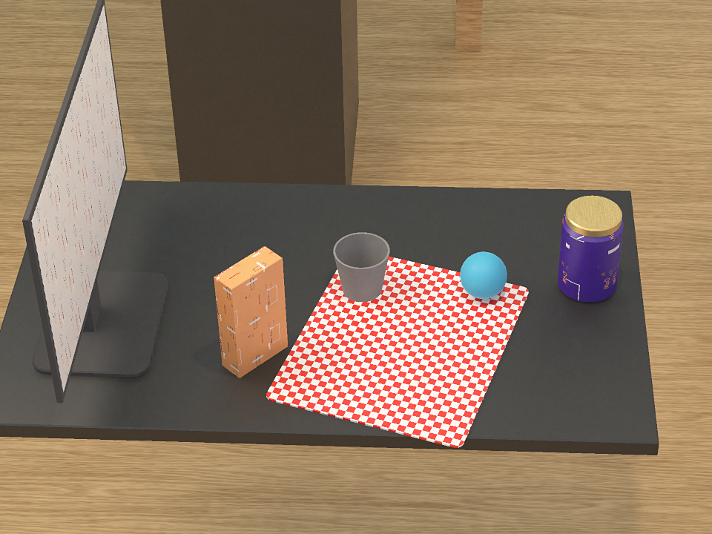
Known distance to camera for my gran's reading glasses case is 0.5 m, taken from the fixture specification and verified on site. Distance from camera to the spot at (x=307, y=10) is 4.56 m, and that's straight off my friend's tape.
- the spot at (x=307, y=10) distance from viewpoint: 4.56 m
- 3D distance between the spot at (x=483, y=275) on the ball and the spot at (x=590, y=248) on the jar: 0.21 m
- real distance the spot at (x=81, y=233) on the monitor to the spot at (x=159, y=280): 0.32 m
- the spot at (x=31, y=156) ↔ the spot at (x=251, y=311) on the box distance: 2.6 m
